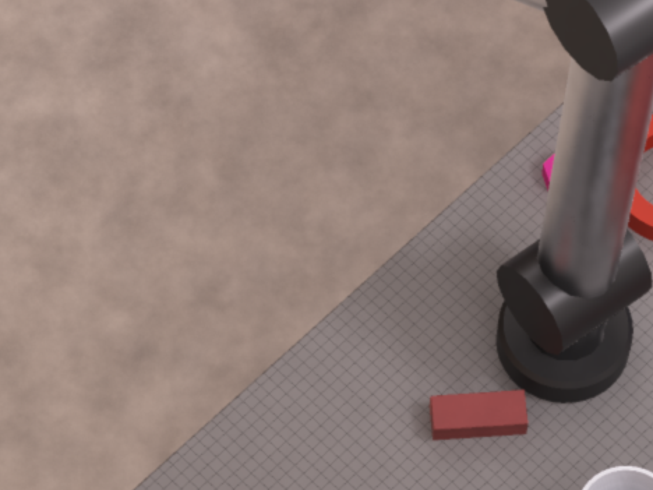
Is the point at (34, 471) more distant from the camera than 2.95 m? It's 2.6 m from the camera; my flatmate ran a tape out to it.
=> no
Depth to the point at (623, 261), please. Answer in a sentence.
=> The camera is 1.87 m from the point at (623, 261).
